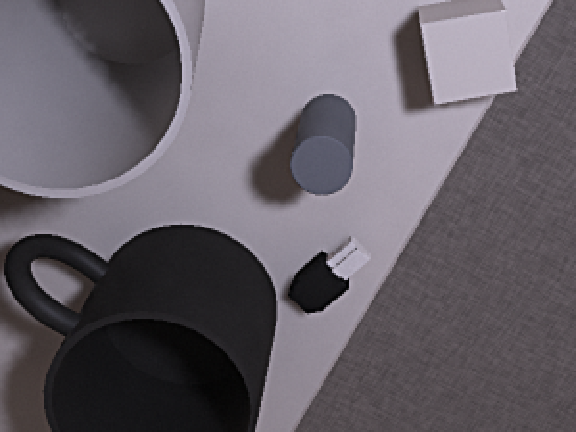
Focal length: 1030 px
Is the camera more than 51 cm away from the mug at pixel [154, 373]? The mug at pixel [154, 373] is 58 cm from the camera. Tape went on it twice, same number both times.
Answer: yes
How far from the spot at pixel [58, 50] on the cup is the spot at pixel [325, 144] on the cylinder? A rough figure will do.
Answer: 14 cm
